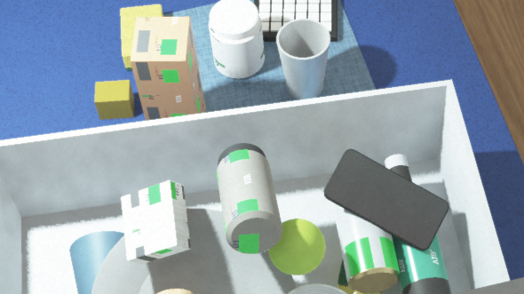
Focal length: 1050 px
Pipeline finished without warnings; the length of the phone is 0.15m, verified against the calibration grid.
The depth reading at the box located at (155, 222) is 1.26m.
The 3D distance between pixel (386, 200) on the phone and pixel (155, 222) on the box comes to 0.29m.
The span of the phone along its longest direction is 0.15m.
